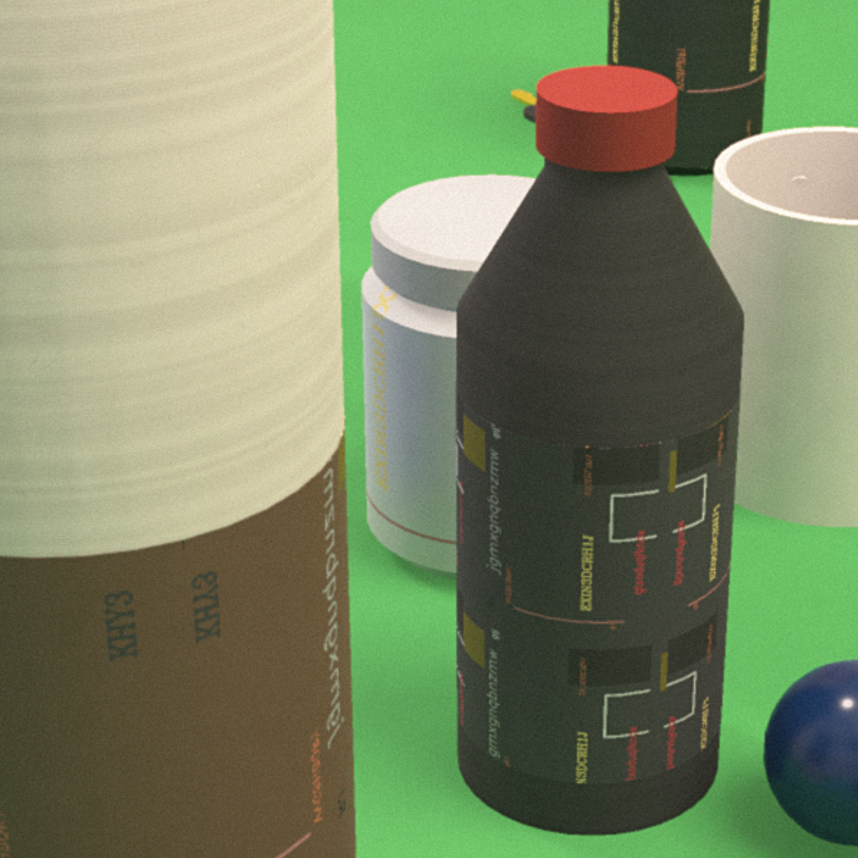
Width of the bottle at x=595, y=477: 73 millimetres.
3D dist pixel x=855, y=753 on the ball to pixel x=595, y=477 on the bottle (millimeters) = 102
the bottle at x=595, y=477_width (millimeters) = 73
